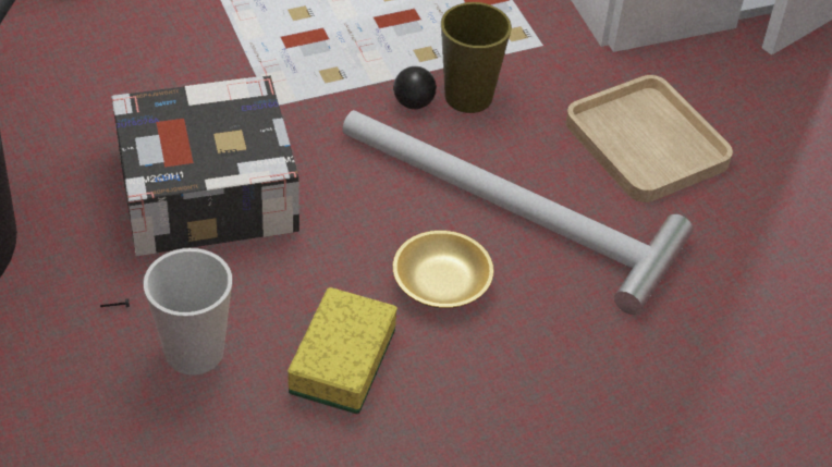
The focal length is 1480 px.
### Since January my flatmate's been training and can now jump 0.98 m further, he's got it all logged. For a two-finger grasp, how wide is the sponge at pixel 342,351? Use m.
0.07

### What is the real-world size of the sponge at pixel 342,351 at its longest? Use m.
0.1

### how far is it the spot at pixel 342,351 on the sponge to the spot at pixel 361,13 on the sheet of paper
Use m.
0.47

